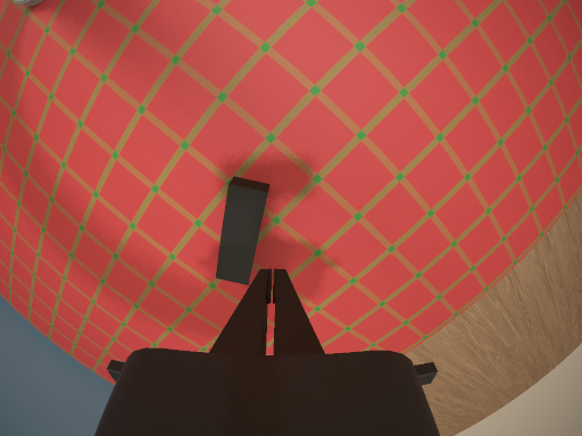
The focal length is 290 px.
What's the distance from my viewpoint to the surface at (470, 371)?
approx. 198.7 centimetres
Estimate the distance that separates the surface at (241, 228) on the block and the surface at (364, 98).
approx. 15.5 centimetres
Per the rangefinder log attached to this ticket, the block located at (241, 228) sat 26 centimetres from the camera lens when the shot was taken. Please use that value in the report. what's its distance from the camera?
26 centimetres
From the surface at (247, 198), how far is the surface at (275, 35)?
approx. 14.5 centimetres
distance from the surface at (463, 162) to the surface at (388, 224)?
approx. 10.5 centimetres
